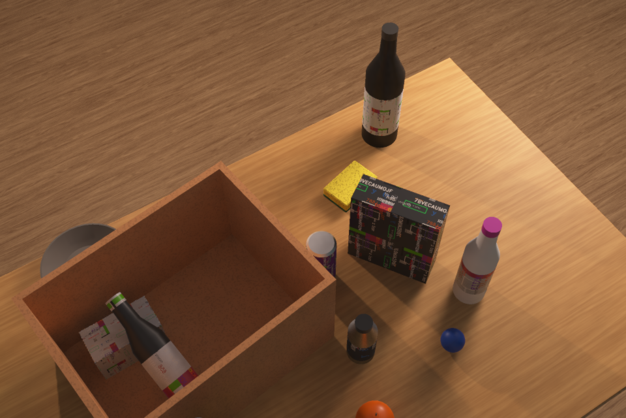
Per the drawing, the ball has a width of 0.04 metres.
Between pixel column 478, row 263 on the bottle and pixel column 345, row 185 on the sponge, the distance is 0.34 metres.
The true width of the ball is 0.04 metres.
